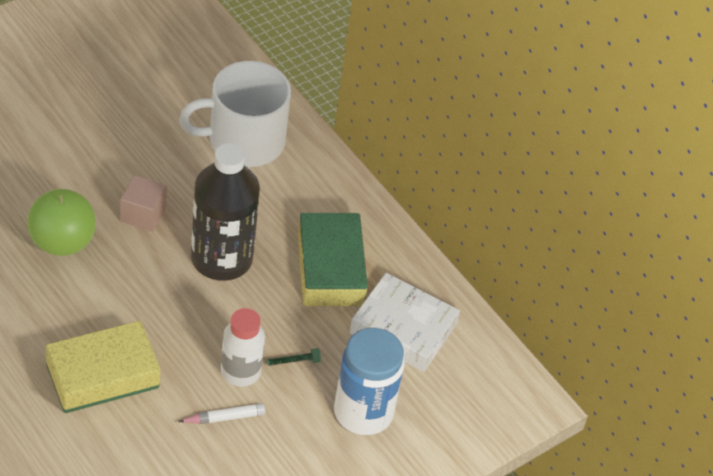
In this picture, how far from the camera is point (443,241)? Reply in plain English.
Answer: The distance between the lens and point (443,241) is 2.8 m.
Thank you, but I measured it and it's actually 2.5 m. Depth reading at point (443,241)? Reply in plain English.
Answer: Point (443,241) sits 2.5 m from the camera.
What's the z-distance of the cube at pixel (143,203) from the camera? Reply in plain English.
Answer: Along the camera's viewing axis, the cube at pixel (143,203) is 1.84 m out.
